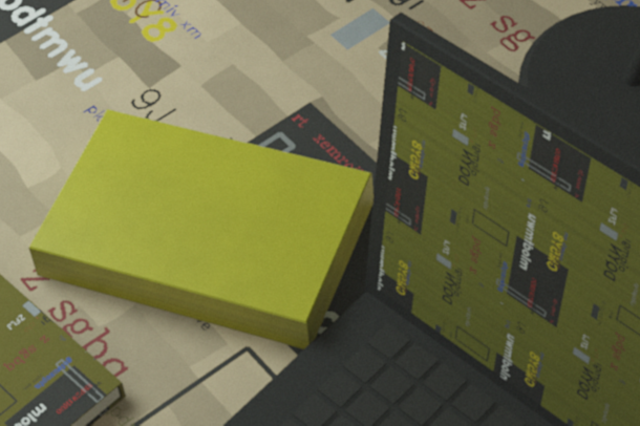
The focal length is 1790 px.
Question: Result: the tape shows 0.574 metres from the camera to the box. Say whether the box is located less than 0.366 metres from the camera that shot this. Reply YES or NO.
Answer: NO

